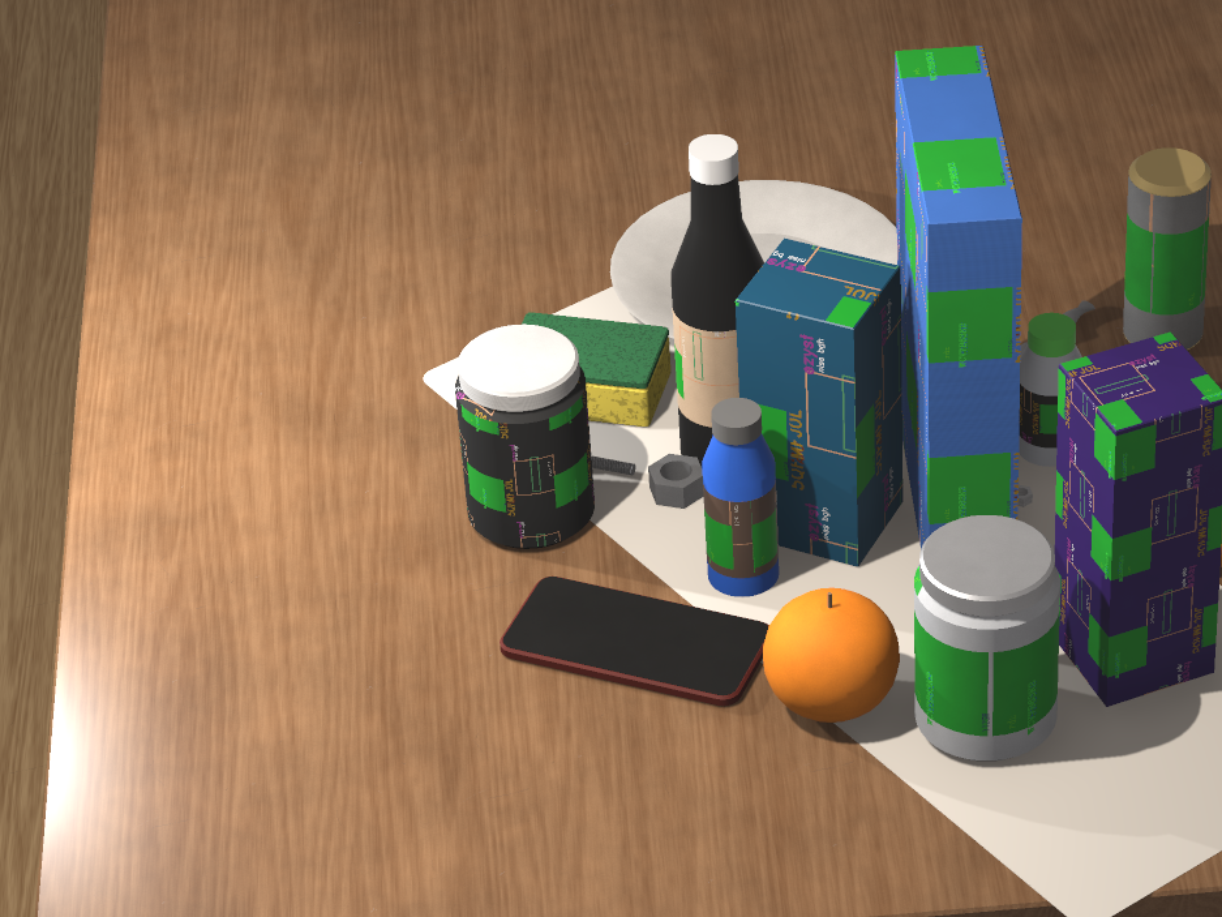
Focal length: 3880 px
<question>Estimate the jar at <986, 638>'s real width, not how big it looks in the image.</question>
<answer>0.08 m.</answer>
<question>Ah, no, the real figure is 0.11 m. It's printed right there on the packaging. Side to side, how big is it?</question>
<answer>0.11 m.</answer>
